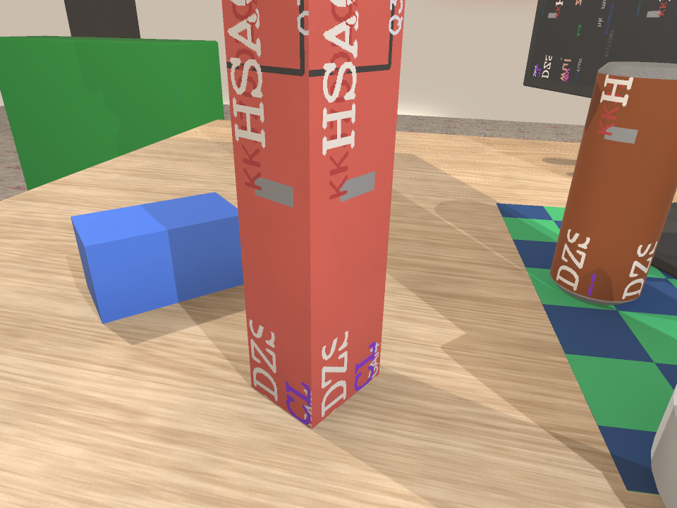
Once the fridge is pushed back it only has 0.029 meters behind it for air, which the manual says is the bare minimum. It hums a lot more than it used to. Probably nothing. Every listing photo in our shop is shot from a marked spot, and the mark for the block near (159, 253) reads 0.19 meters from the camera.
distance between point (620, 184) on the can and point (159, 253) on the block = 0.182 meters
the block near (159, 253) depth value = 0.19 meters
